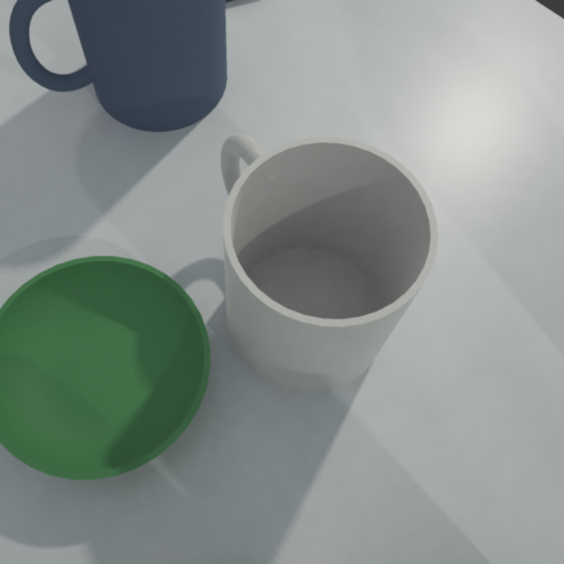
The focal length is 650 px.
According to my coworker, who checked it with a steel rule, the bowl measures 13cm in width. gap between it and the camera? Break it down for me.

Actual size ≈ 13.0 cm (given)
Edges: (9, 451), (177, 283)
Size in the image = √((177 - 9)² + (451 - 283)²) = 238 px
Distance = focal length × actual size / size in the image = 650 × 13.0 / 238 = 35.5 cm
